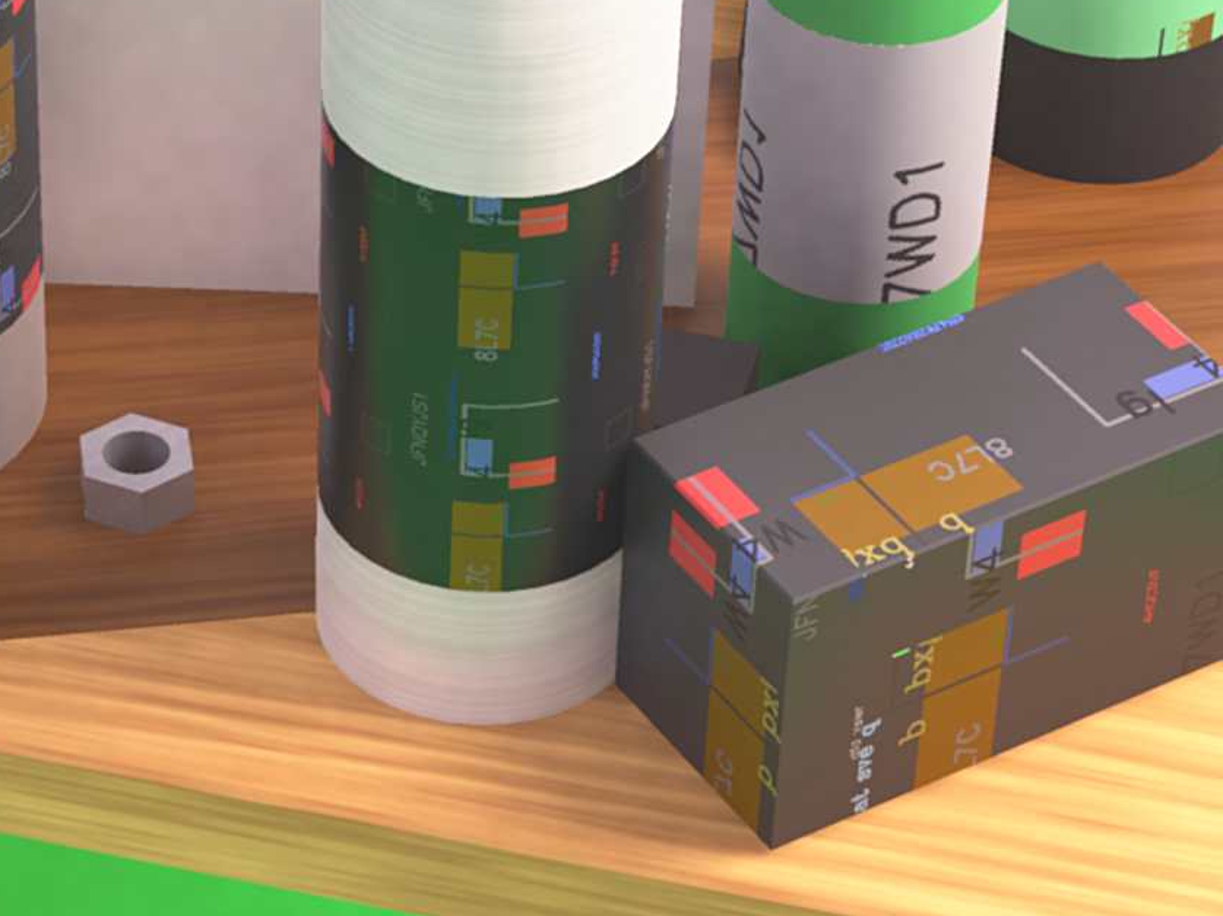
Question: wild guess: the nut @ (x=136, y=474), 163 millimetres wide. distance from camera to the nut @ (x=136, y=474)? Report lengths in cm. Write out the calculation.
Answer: Physical size ≈ 2.6 cm
Edge pixels: (82, 474), (192, 474)
Apparent size = 192 - 82 = 110 px
Focal length ≈ 5340 px
Depth = focal length * physical size / apparent size = 5340 * 2.6 / 110 = 126.2 cm
